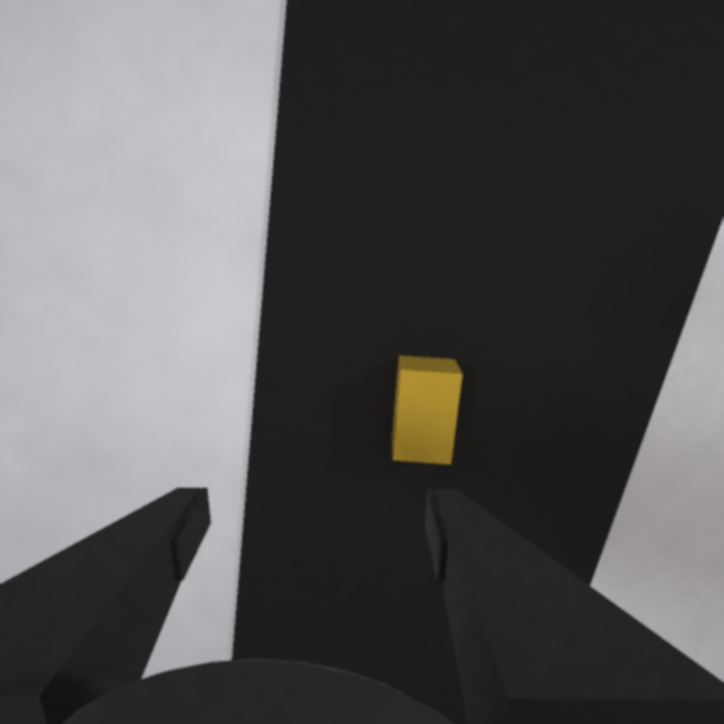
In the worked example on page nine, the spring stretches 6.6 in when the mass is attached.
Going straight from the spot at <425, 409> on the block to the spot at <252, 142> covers 5.8 in.
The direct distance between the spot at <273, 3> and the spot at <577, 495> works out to 11 in.
